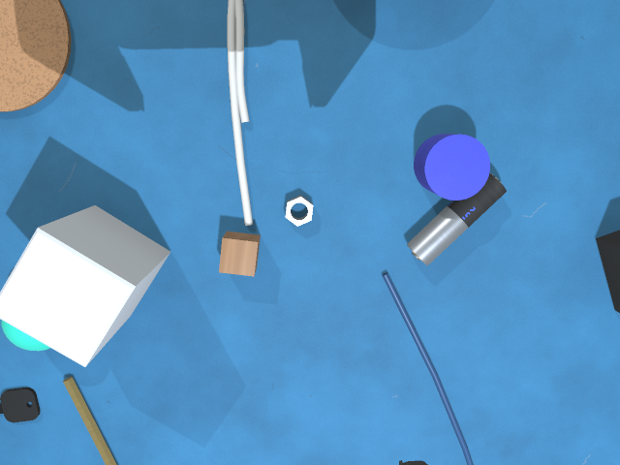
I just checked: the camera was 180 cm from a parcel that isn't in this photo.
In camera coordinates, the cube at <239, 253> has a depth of 31.8 cm.
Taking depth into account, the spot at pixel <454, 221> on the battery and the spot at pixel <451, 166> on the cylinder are 3.6 cm apart.
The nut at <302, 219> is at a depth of 32.8 cm.
